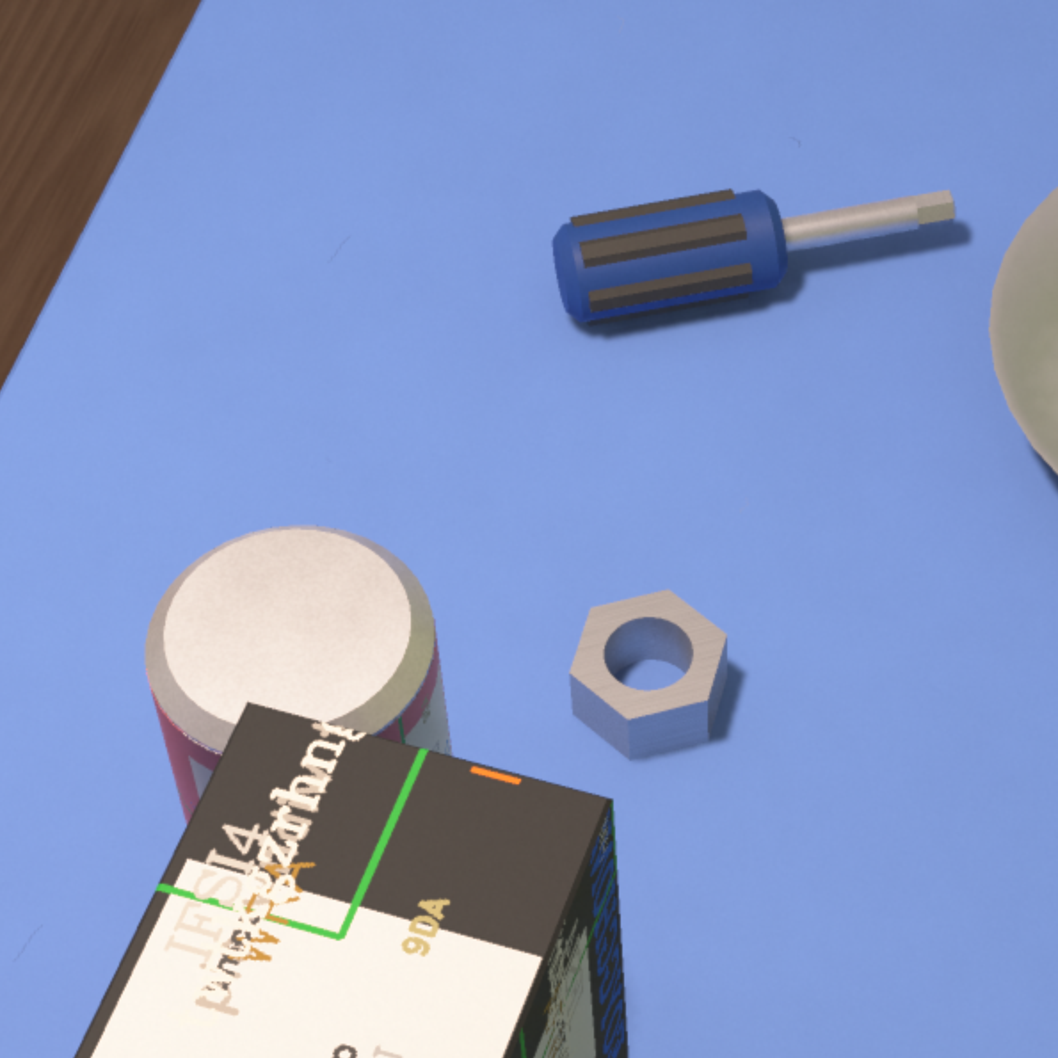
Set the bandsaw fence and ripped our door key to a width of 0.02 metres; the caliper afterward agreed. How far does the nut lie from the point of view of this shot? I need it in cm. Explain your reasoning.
True size ≈ 3.6 cm
Endpoints: (572, 693), (726, 656)
Size in pixels = √((726 - 572)² + (693 - 656)²) = 158 px
Focal length ≈ 3170 px
Distance = focal length × true size / size in pixels = 3170 × 3.6 / 158 = 72.2 cm
